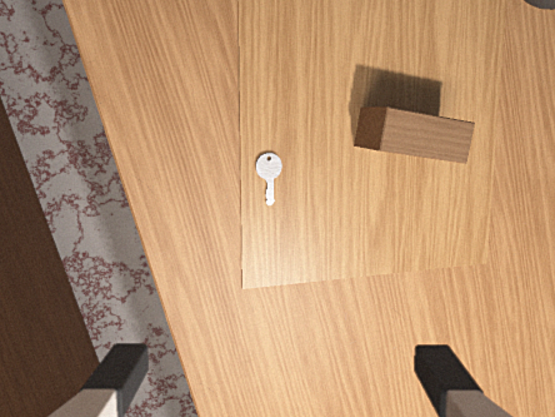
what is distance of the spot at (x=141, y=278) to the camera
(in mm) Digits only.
1152
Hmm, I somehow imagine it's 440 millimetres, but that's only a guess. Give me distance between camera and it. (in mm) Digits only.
1152
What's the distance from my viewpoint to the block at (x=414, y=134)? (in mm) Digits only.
312
